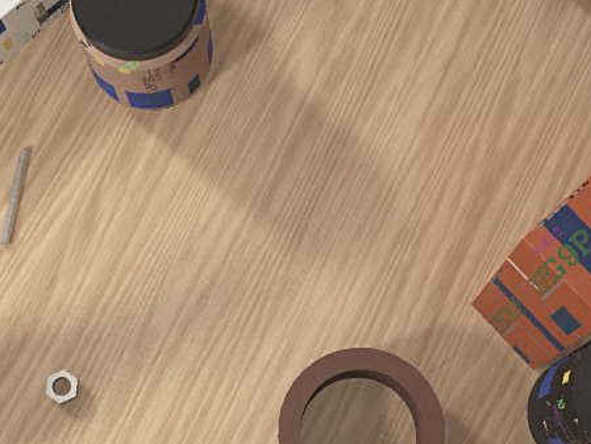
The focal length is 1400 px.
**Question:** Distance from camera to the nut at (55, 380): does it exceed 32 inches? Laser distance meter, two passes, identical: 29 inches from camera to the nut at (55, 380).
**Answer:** no

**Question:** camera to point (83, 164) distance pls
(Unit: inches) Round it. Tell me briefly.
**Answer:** Depth: 30 inches.

